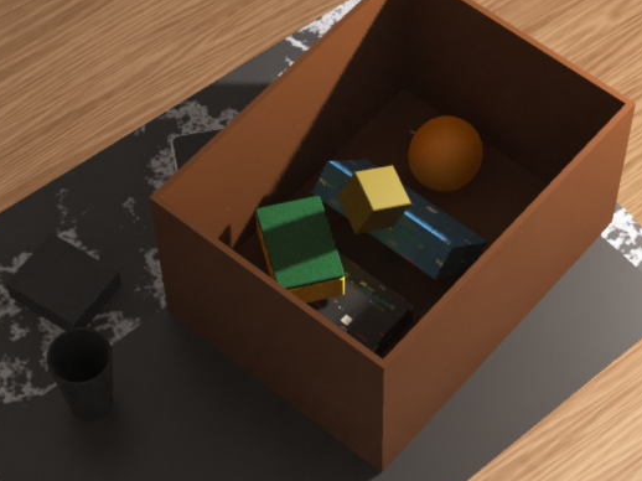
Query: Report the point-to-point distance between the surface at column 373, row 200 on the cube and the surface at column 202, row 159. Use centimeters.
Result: 18cm
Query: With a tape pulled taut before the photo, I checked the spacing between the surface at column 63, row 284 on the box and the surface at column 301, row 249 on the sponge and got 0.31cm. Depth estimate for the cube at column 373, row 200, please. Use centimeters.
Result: 201cm
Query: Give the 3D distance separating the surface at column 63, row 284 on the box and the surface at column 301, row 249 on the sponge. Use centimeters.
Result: About 26cm, going by the photo. Is 0.31cm a typo?
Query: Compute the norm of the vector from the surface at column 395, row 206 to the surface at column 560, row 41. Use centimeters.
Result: 114cm
